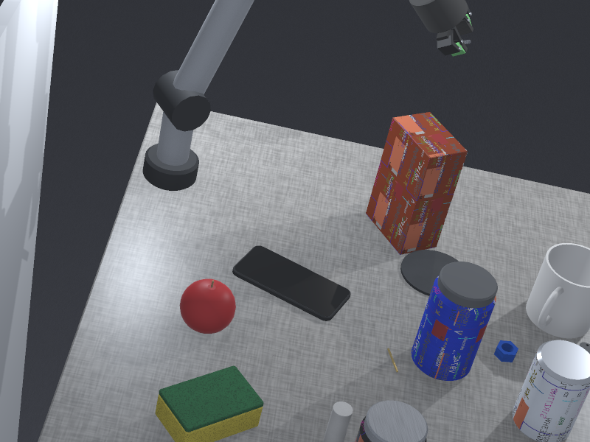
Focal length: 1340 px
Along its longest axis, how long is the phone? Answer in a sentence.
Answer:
The true length of the phone, not its pixel size, is 0.5 feet.
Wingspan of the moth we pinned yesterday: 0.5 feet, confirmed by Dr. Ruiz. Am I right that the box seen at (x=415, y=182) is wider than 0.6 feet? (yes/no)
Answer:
no
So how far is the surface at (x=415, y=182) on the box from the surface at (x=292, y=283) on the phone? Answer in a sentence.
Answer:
As the crow flies, the surface at (x=415, y=182) on the box to the surface at (x=292, y=283) on the phone is 0.7 feet.
